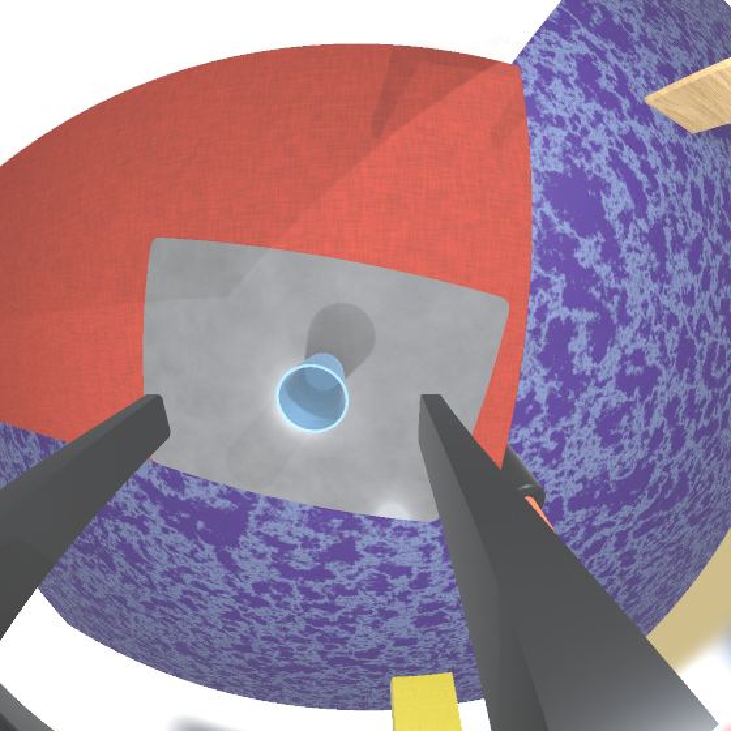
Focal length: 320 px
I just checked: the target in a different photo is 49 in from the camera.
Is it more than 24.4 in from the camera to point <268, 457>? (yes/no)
No.
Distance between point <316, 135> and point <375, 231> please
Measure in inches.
5.9 in.
